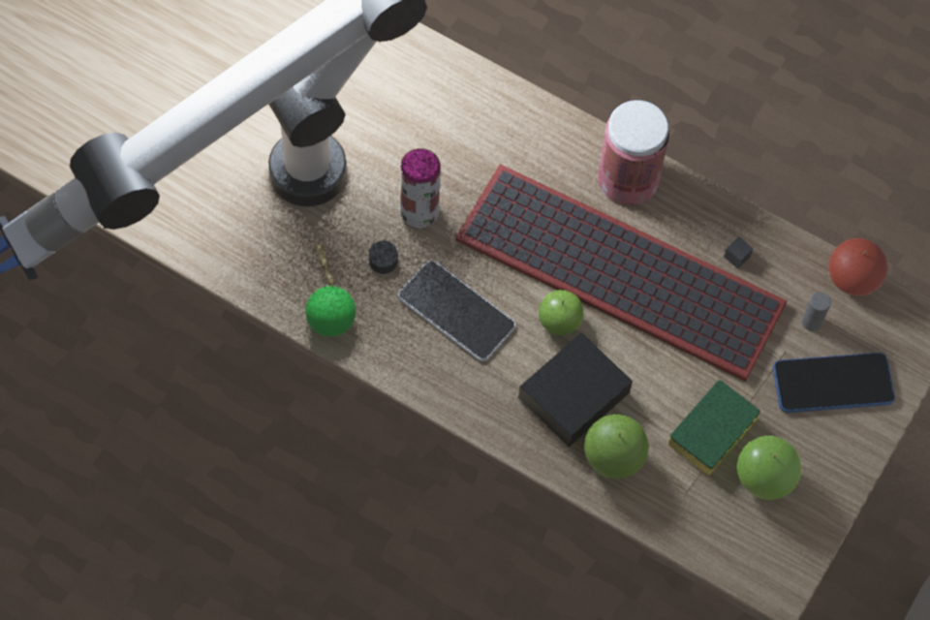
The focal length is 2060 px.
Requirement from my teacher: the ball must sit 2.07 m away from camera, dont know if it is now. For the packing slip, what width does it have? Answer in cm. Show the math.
Distance from the camera ≈ 268.5 cm
Endpoints: (308, 300), (353, 322)
Apparent size = √((353 − 308)² + (322 − 300)²) = 50 px
Actual size = distance from the camera × apparent size ÷ focal length = 268.5 × 50 ÷ 2060 = 6.5 cm
